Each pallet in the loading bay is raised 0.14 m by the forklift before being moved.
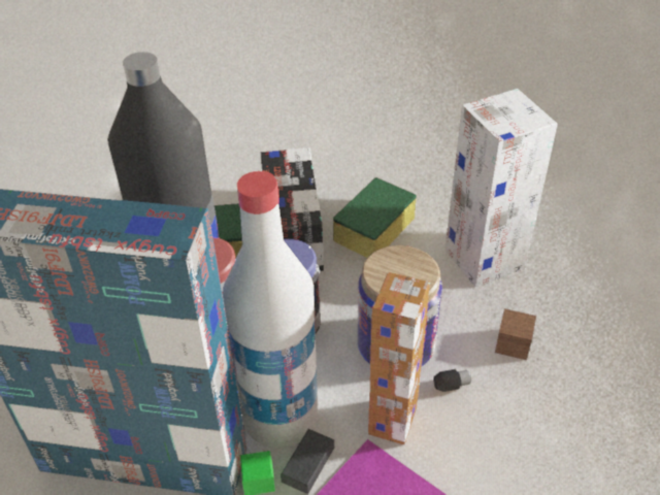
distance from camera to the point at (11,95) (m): 1.22
